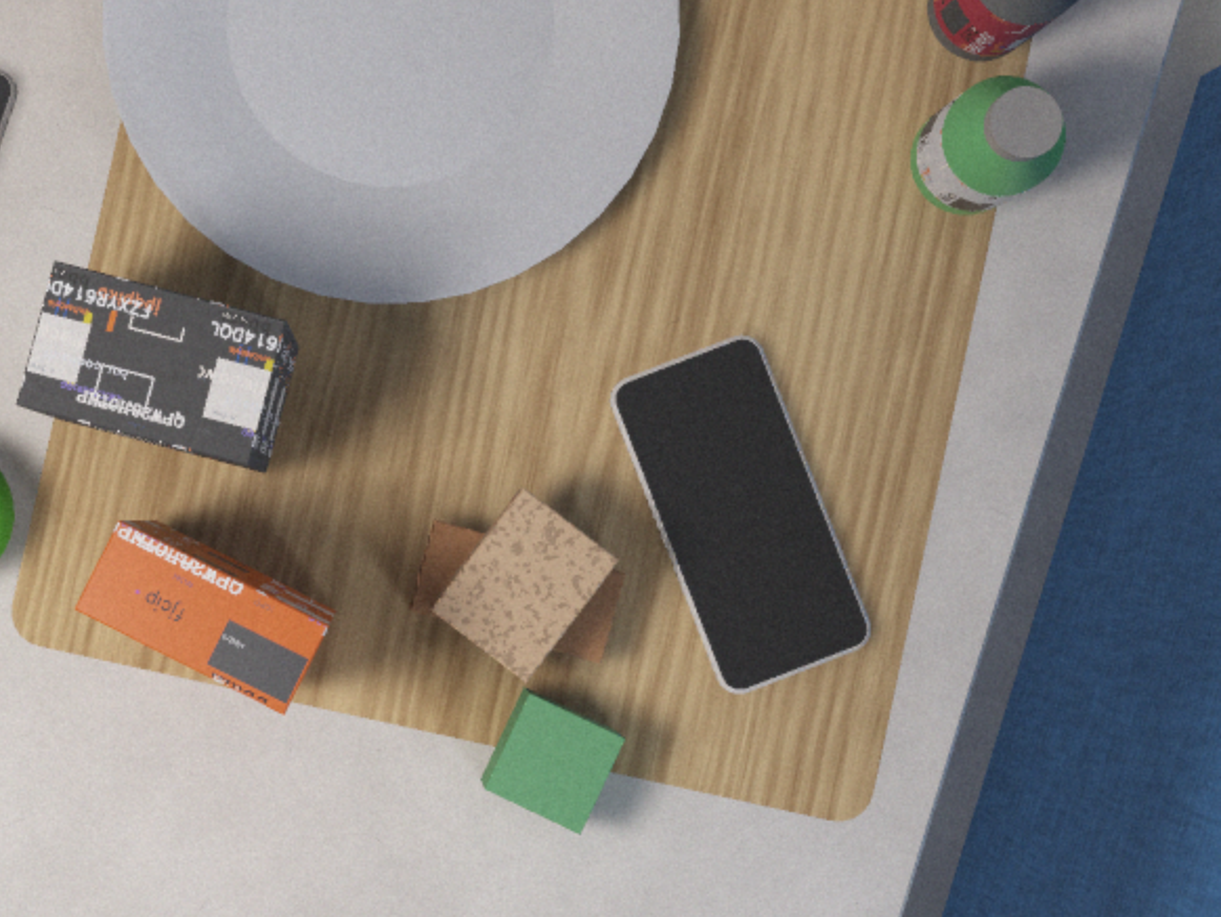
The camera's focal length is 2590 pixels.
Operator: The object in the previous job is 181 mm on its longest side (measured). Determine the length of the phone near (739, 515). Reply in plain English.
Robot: Maybe 152 mm.
